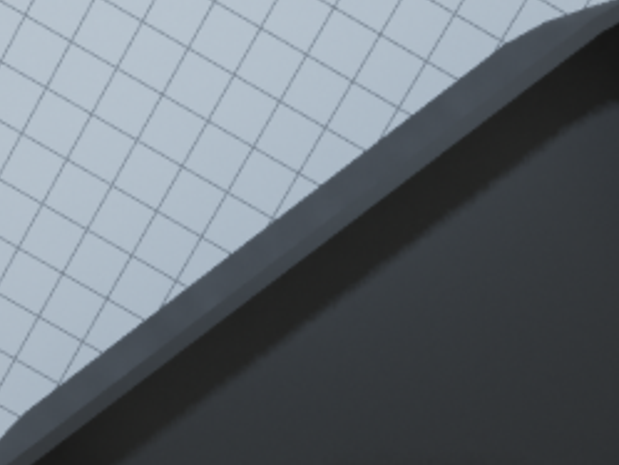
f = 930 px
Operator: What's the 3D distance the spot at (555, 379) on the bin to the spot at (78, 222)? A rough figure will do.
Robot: That's roughly 15 centimetres.
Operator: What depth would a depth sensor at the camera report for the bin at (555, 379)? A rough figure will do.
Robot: It's about 28 centimetres away.
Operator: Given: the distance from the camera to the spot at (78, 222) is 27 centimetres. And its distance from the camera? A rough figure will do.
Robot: The camera is 27 centimetres from the spot at (78, 222).
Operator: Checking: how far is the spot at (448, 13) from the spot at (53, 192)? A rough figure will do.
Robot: Straight line: 12 centimetres.
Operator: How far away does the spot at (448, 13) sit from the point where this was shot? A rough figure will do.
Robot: 27 centimetres.
